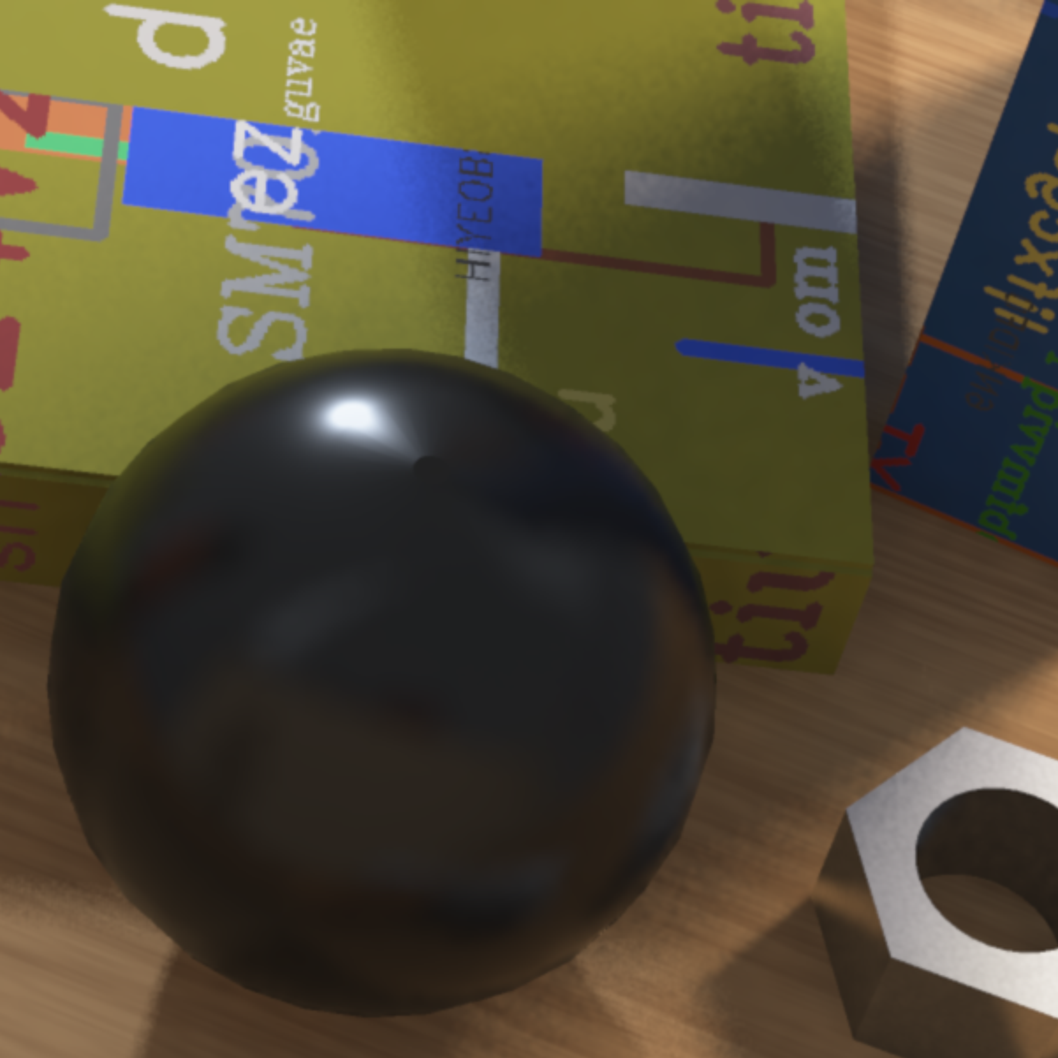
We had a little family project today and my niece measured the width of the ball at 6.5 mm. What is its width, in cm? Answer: About 6.5 centimeters, going by the photo. Is 6.5 mm a typo?
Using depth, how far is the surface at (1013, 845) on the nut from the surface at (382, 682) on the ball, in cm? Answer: About 9.6 centimeters
